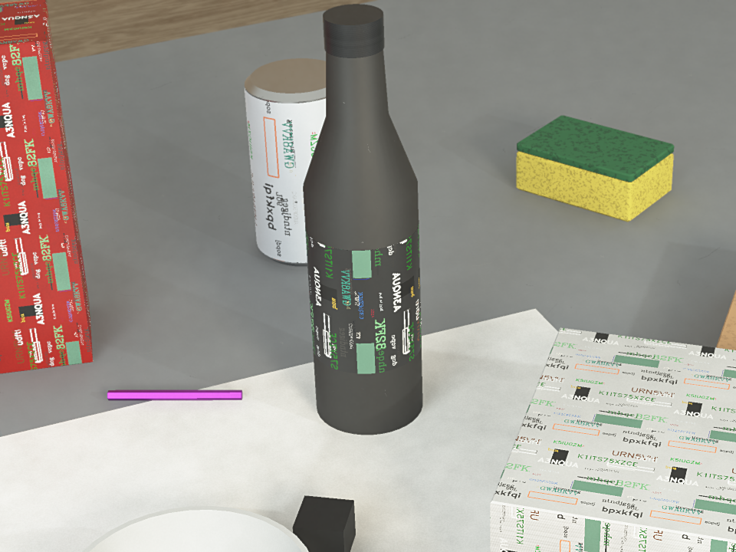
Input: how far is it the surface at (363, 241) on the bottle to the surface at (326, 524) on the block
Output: Around 0.145 meters
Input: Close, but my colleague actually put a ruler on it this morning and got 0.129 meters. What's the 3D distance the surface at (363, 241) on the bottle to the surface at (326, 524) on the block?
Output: 0.129 meters
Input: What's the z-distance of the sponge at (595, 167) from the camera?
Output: Around 0.951 meters
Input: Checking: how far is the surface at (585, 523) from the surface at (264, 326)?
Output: Around 0.285 meters
